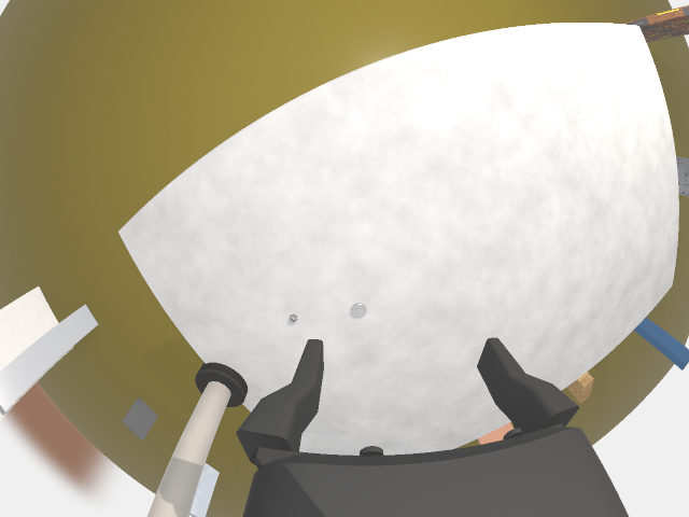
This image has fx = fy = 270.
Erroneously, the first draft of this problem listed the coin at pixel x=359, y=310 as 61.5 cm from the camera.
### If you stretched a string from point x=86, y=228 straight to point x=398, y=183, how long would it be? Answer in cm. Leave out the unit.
165.8

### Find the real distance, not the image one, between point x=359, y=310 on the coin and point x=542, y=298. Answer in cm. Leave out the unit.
29.4

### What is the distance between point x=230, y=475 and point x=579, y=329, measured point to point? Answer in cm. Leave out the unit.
272.8

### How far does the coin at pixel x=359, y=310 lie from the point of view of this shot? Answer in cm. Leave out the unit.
33.8

